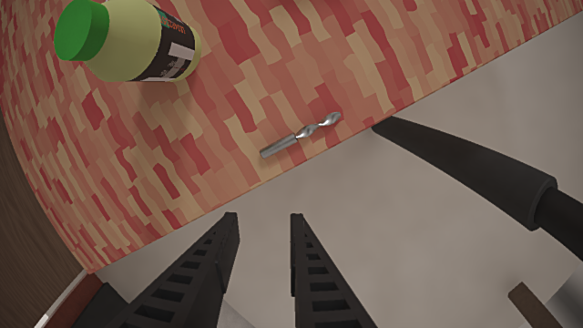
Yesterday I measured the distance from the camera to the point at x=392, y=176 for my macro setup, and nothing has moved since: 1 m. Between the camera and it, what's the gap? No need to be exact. 1 m
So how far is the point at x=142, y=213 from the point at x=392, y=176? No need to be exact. about 0.99 m
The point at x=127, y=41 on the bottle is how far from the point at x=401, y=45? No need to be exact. about 0.2 m
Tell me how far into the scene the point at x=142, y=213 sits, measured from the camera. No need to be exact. about 0.22 m
